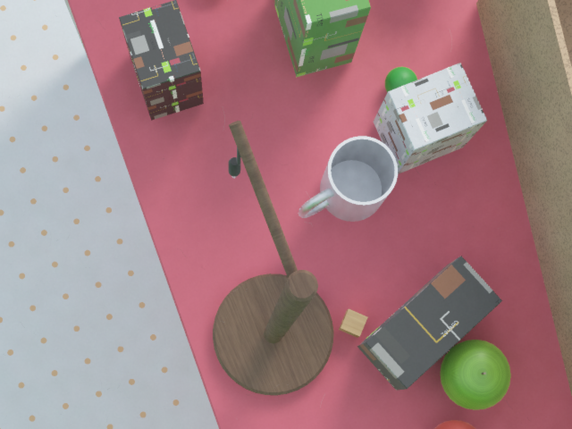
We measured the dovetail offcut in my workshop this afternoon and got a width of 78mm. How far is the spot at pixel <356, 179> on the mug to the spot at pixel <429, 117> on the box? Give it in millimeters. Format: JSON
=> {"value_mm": 137}
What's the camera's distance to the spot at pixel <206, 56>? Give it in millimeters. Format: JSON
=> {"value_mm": 1236}
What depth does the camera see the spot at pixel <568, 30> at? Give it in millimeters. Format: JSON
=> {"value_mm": 1259}
